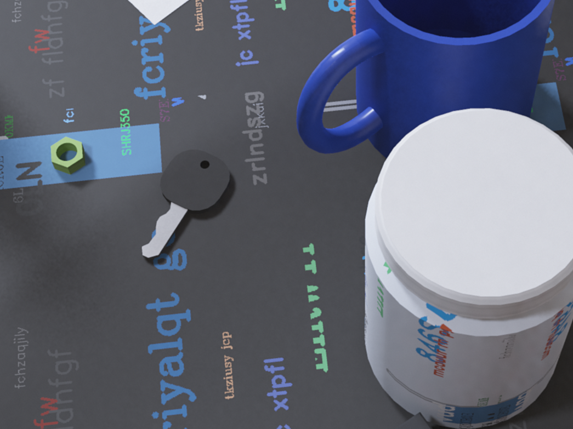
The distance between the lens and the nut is 57.4 cm.
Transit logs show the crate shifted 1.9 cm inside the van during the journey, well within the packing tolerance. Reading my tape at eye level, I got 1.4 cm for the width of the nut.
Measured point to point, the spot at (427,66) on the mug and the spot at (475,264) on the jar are 10.8 cm apart.
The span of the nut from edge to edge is 1.4 cm.
